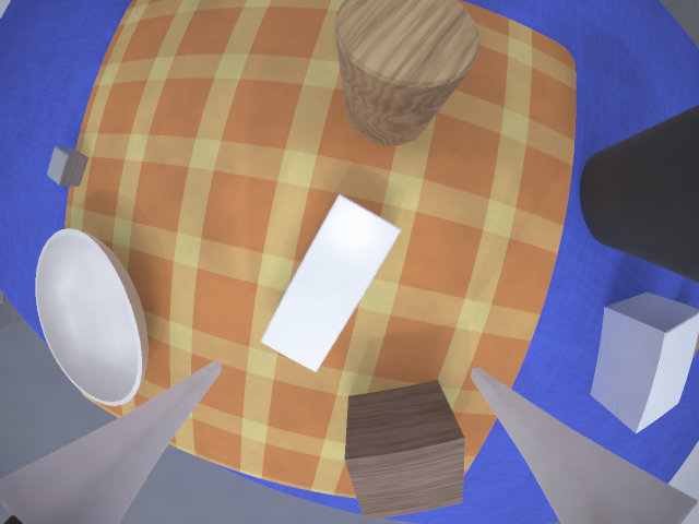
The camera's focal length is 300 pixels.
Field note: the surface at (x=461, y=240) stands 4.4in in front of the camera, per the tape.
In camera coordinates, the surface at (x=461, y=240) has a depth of 4.4in.
